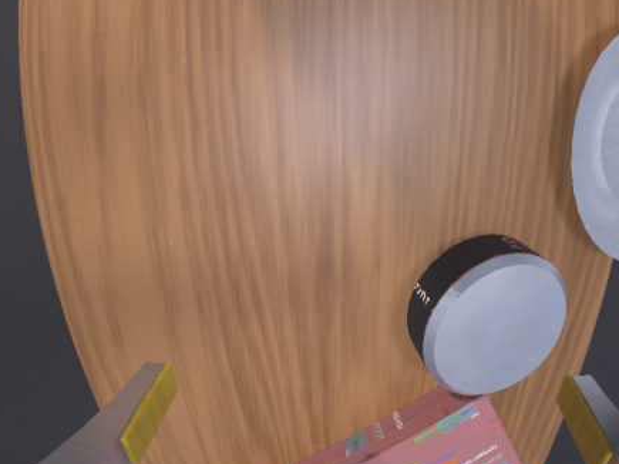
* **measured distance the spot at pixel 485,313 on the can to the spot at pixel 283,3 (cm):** 16.7
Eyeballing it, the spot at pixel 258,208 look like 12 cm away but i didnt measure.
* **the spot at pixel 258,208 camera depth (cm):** 19.5
